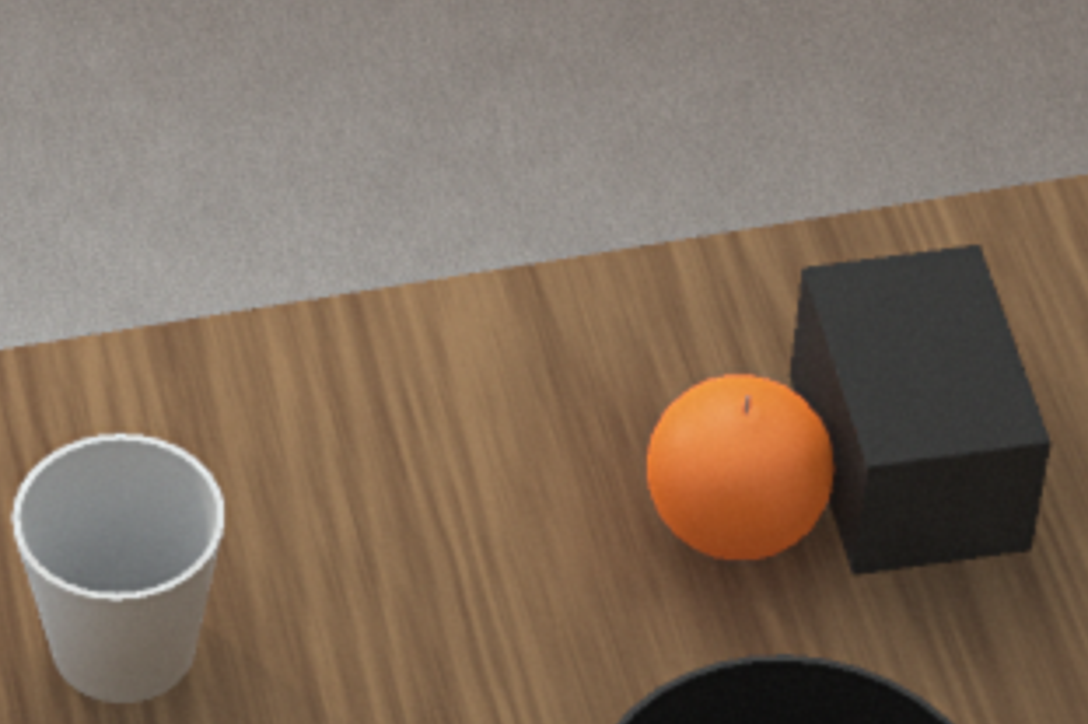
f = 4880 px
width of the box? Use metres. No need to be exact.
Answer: 0.1 m.
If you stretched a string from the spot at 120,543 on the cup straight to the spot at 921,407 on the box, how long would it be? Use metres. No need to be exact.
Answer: 0.4 m.
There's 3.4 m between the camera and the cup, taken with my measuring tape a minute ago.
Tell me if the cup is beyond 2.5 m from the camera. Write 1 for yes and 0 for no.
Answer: 1
